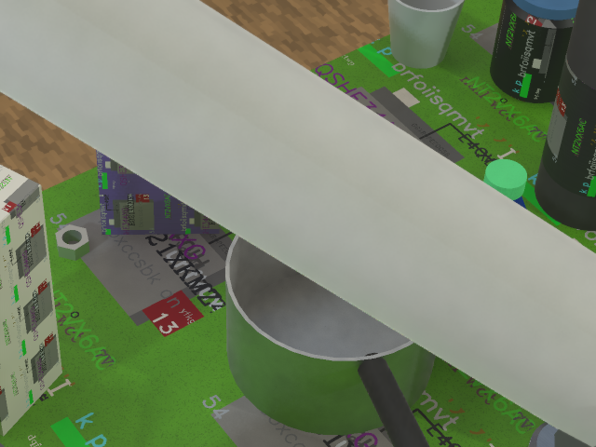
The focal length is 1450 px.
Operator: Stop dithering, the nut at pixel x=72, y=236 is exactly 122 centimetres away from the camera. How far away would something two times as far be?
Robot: 244 centimetres
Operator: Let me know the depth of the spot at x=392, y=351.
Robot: roughly 103.9 centimetres
